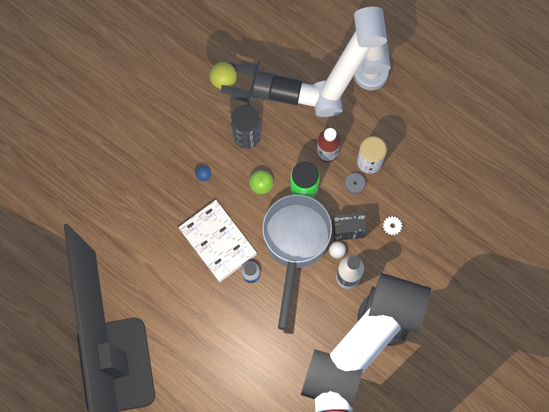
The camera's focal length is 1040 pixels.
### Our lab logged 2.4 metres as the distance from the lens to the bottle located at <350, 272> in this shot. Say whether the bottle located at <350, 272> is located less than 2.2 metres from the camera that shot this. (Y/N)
N

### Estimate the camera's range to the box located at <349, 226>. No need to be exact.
2.5 metres

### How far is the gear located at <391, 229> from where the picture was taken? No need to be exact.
2.6 metres

